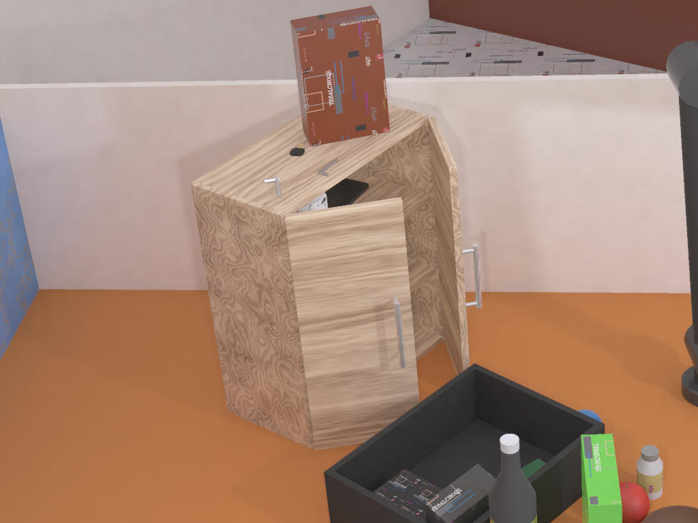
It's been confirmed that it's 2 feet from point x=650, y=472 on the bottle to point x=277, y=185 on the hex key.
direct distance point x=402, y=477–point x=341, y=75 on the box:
1.8 feet
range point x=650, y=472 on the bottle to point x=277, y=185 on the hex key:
2 feet
